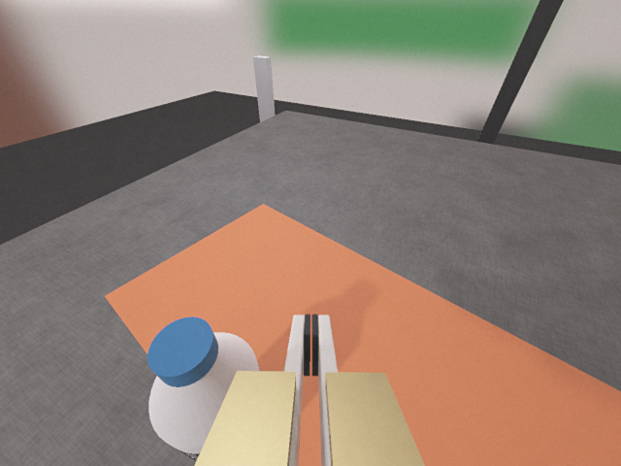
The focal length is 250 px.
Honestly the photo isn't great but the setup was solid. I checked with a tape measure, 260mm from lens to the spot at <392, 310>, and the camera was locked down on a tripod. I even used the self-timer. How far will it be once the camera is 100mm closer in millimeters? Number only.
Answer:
160
